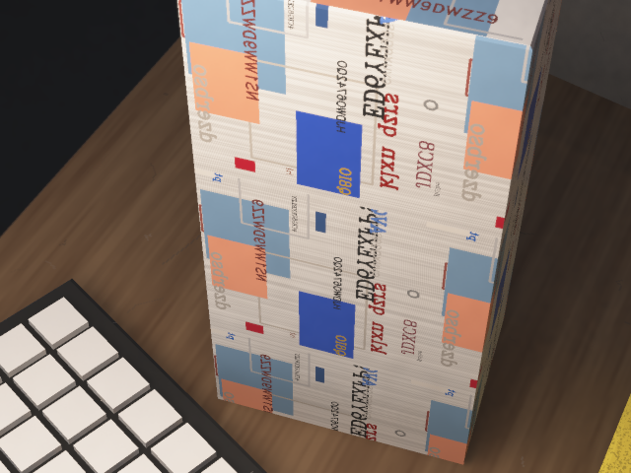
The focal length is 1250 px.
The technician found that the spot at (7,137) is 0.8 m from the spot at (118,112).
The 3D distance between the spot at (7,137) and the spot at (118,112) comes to 0.8 m.
